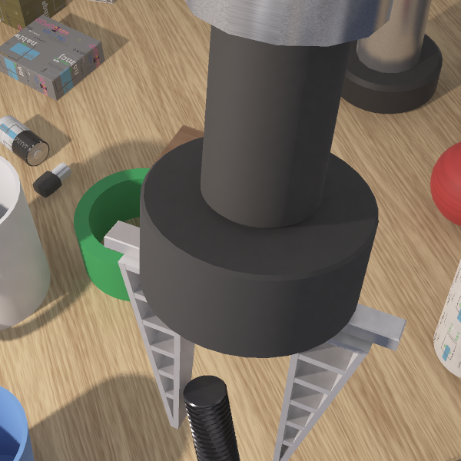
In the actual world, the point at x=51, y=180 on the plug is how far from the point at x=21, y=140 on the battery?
49 millimeters
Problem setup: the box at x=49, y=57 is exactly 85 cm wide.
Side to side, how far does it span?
Roughly 85 millimeters. The 85 cm figure must have the wrong number or unit.
